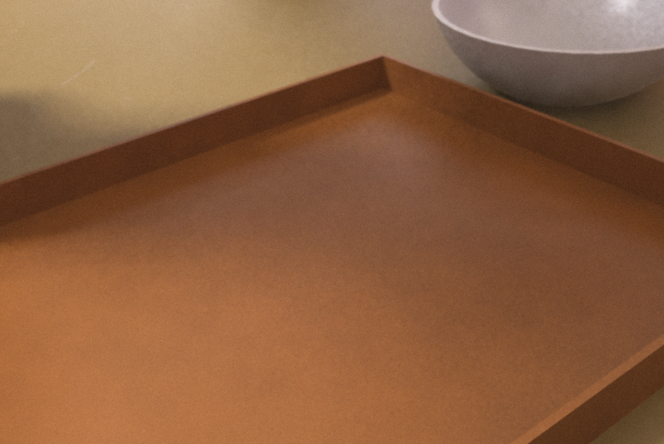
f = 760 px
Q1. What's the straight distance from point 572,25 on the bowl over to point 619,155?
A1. My estimate is 5.9in.

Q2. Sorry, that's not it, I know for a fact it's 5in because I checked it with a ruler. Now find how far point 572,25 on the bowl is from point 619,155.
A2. The stated value is 5in.

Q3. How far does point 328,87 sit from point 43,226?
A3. Straight line: 4.8in.

